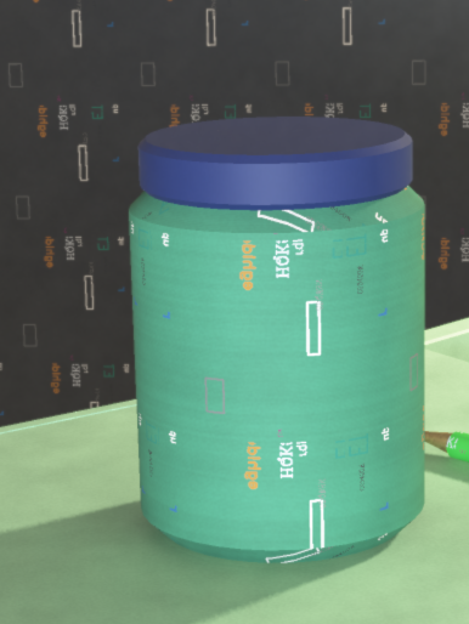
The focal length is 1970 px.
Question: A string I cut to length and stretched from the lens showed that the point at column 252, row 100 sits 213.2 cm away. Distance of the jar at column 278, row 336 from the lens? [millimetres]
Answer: 379 mm.

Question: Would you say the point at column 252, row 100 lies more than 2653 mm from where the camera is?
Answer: No.

